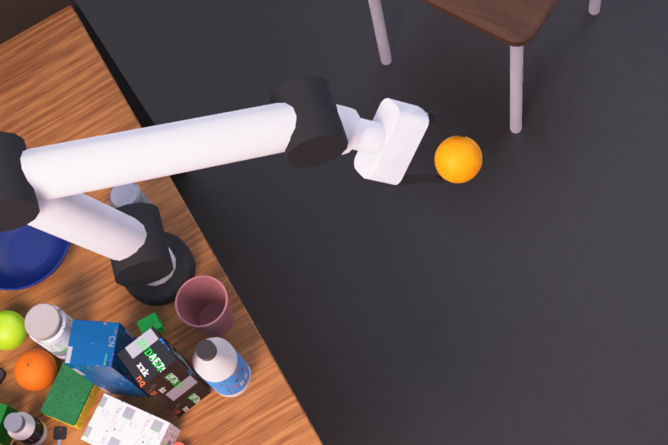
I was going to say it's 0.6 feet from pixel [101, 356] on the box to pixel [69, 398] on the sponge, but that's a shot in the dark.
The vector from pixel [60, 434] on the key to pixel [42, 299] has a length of 0.8 feet.
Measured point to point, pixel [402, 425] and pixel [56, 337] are 3.4 feet apart.
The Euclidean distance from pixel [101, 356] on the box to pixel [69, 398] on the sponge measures 0.7 feet.
